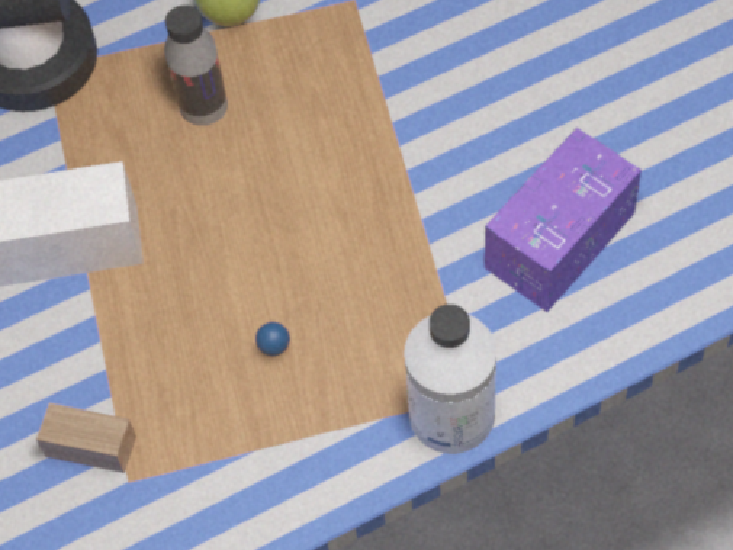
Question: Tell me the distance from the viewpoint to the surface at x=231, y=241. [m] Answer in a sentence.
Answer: I'd say 1.54 m.

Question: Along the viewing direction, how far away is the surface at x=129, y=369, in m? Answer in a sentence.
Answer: It's roughly 1.48 m from the lens.

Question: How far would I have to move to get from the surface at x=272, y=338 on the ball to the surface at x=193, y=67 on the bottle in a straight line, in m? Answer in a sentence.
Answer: It's about 0.24 m.

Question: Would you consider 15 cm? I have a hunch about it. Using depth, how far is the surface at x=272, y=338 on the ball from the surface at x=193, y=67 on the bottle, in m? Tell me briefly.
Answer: approx 0.24 m

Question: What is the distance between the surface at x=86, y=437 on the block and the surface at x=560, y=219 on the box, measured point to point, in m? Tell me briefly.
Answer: About 0.41 m, straight-line.

